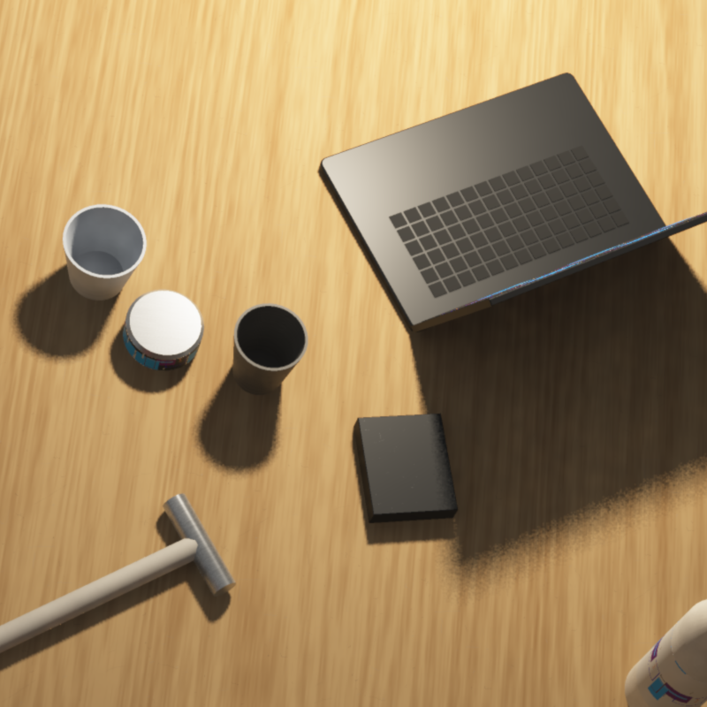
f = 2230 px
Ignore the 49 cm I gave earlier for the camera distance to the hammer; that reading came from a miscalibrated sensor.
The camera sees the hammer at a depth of 226 cm.
